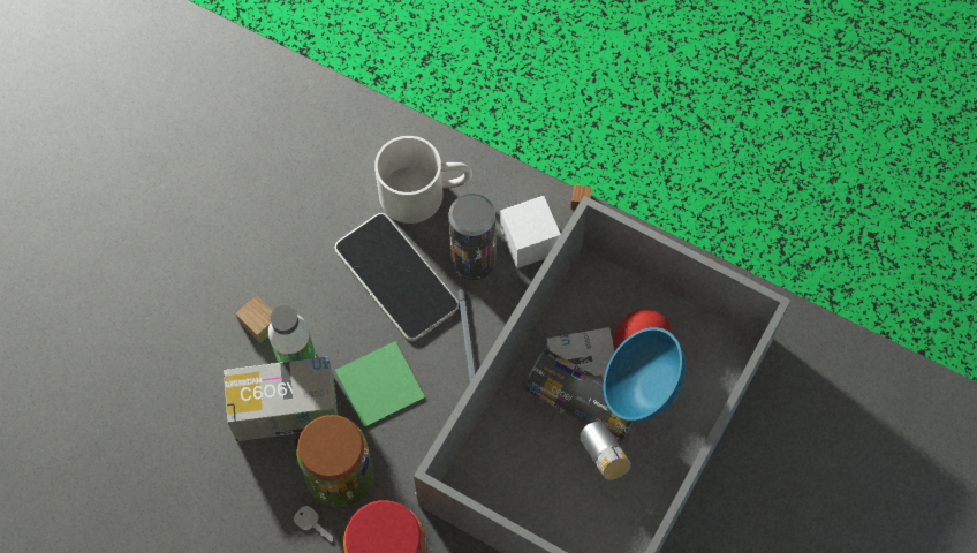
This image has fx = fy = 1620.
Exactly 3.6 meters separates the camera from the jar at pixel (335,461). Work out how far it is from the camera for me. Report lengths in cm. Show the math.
Distance from the camera ~ 360.0 cm (your figure)
So the depth is 360.0 cm.
